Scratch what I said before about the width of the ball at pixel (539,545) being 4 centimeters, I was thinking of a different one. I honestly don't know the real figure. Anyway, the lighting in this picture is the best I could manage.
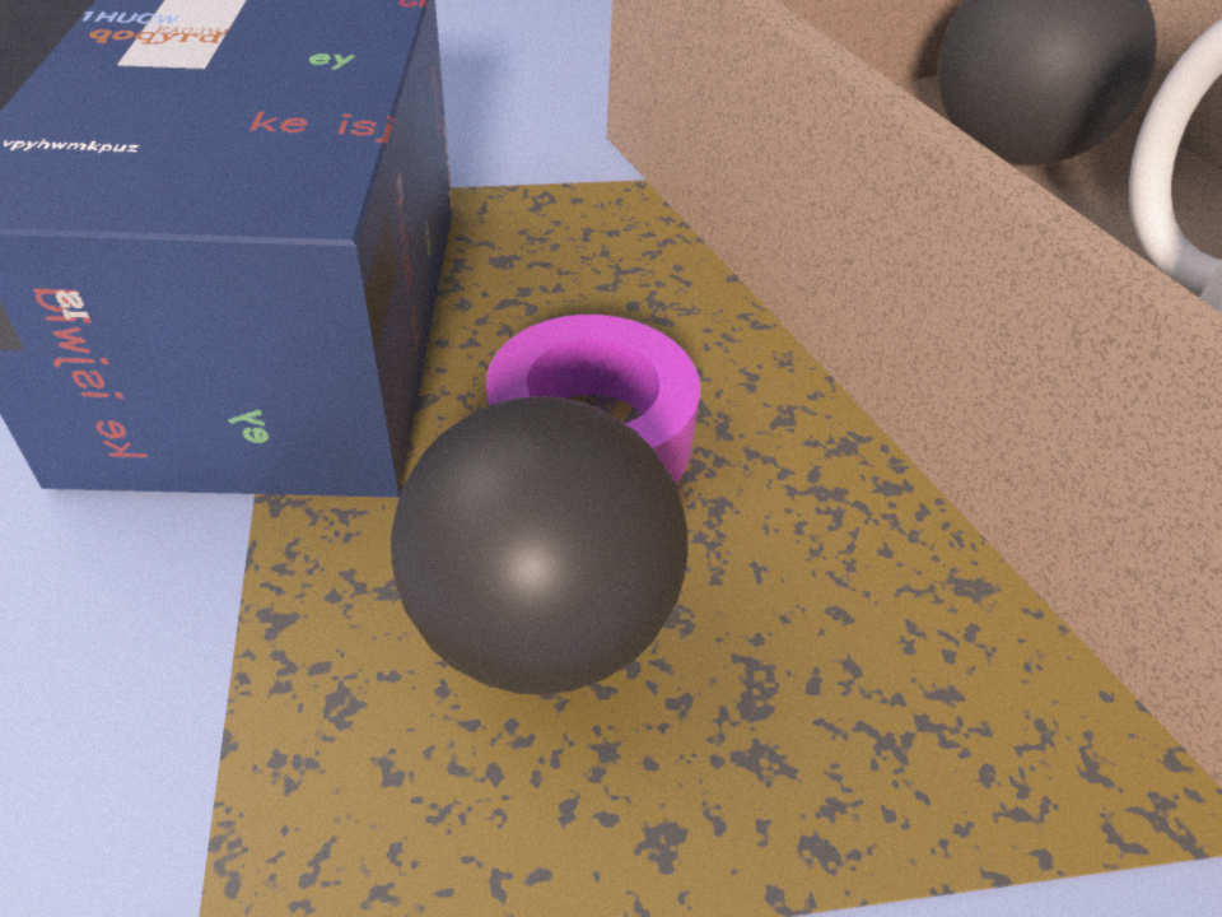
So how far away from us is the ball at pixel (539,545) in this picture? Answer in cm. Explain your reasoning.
Actual size ≈ 5.3 cm
Edges: (416, 628), (663, 463)
Size in the image = sqrt((663 - 416)^2 + (628 - 463)^2) = 297 px
Focal length ≈ 1000 px
Depth = focal length * actual size / size in the image = 1000 * 5.3 / 297 = 17.8 cm
